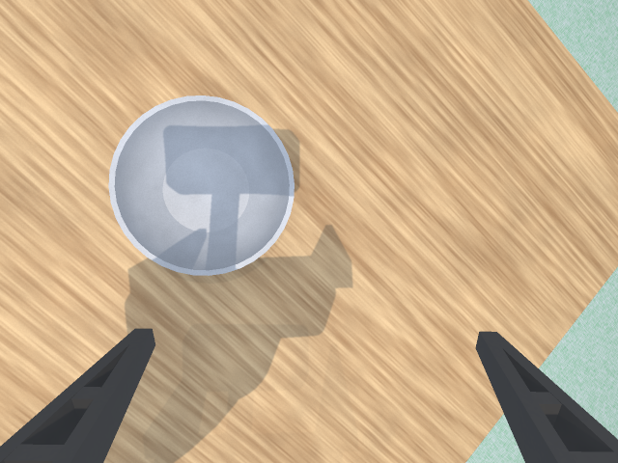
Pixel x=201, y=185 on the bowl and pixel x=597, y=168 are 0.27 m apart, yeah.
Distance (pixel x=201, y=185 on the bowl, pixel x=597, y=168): 0.27 m
